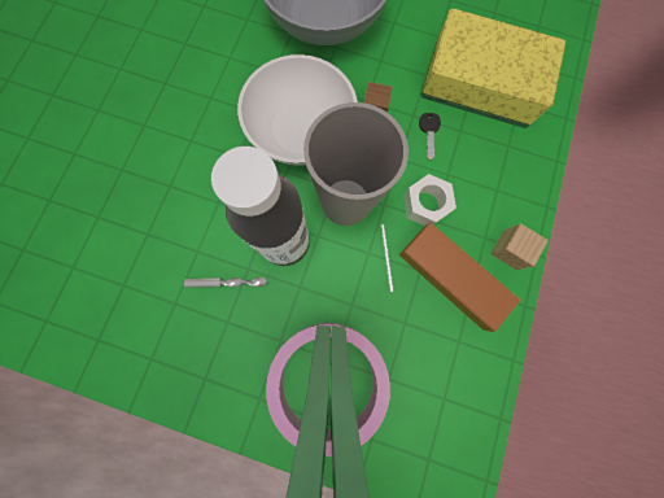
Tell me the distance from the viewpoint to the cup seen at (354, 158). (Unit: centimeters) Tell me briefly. Looks like 25.9cm.
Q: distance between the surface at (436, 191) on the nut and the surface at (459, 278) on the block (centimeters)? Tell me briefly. Just about 8.2cm.
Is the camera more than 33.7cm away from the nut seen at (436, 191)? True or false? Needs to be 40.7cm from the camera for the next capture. False
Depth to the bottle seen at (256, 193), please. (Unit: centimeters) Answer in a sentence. It's 14.3cm away.
